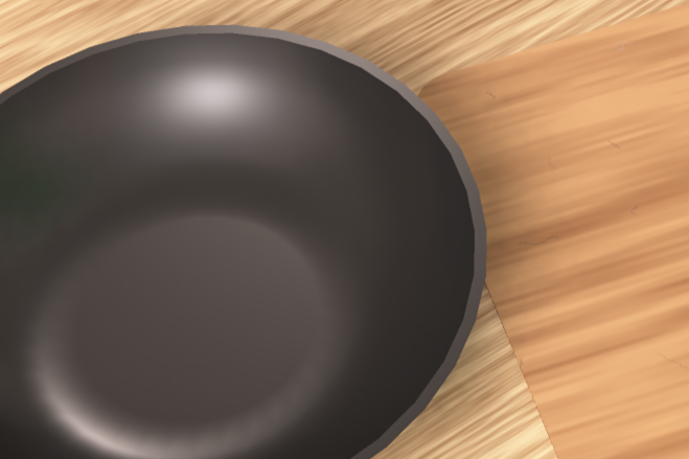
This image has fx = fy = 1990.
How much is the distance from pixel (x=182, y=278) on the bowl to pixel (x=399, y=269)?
59 mm.
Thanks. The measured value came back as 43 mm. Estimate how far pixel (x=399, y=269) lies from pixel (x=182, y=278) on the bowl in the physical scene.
43 mm.
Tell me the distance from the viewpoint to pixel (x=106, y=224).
396 mm.
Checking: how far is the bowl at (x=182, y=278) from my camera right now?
387 mm.
